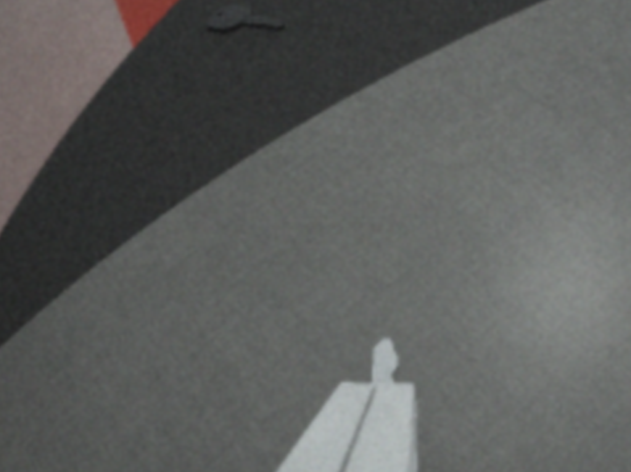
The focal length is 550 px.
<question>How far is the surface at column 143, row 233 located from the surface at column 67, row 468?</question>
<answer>87 mm</answer>
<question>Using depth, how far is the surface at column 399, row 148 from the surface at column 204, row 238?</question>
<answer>78 mm</answer>
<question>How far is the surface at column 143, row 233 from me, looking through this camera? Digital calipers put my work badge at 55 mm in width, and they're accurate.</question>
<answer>205 mm</answer>
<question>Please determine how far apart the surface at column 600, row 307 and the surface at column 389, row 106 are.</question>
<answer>116 mm</answer>
